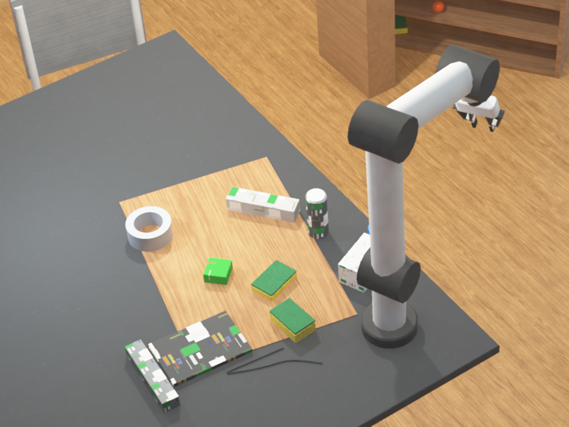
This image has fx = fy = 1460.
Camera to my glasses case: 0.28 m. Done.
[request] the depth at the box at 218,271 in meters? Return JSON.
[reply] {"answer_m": 3.61}
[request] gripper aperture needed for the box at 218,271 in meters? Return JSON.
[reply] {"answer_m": 0.06}
